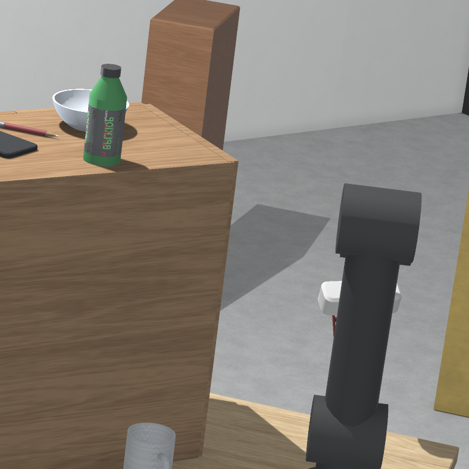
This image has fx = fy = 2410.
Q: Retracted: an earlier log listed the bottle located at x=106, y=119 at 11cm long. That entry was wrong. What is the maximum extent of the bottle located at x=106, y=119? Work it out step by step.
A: Depth ~ 360.0 cm
Edge pixels: (101, 165), (111, 64)
Size in pixels = sqrt((111 - 101)**2 + (165 - 64)**2) = 101 px
Physical size = depth * size in pixels / focal length = 360.0 * 101 / 2410 = 15.1 cm
